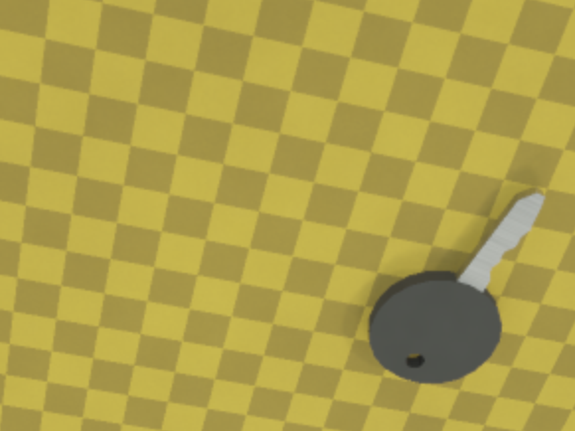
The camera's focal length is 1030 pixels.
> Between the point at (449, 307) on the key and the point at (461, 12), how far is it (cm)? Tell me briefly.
About 6.1 cm, straight-line.
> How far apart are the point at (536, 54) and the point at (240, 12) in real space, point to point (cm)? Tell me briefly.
Approximately 5.3 cm.
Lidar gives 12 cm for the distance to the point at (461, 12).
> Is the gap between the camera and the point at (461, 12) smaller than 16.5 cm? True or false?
True
